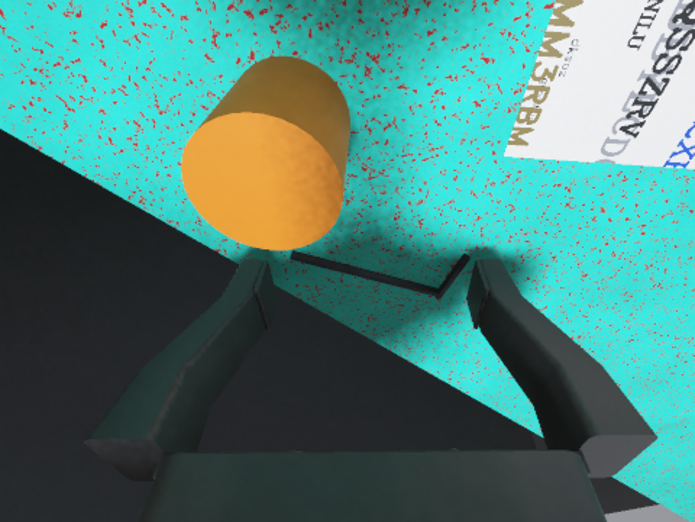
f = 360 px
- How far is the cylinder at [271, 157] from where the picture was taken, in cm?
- Measured from the camera, the cylinder at [271, 157] is 7.7 cm away.
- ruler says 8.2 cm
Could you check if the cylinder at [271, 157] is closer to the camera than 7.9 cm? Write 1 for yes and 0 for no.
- 0
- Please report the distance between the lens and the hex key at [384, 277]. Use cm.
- The hex key at [384, 277] is at a depth of 16.1 cm.
